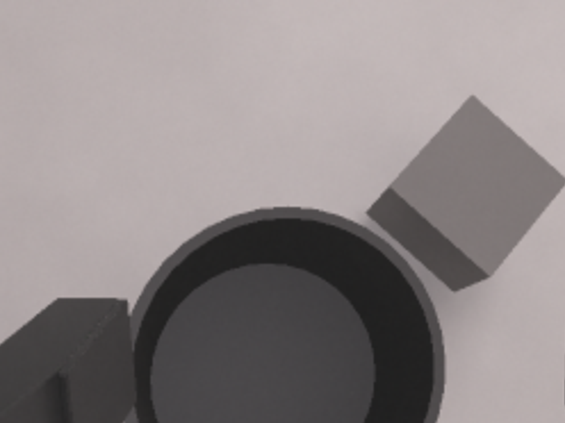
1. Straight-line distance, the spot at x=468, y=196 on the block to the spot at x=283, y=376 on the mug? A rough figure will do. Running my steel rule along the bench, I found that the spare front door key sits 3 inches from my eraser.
3 inches
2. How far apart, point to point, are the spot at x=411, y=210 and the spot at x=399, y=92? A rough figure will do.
3 inches
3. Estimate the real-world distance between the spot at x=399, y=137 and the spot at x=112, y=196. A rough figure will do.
4 inches
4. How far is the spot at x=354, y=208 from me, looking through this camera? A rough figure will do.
13 inches
